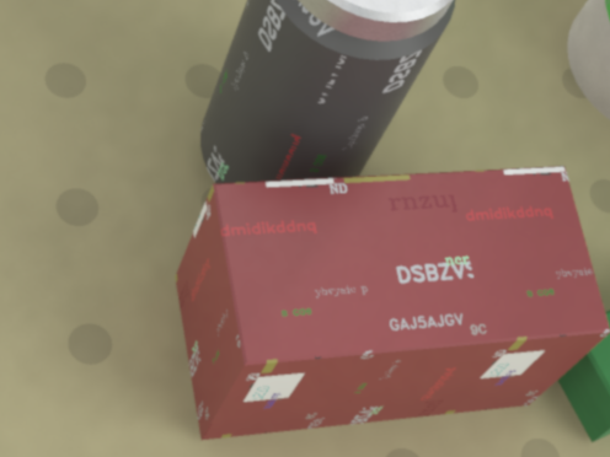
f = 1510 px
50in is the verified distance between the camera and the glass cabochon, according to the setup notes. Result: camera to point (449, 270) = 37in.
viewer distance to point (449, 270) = 37in
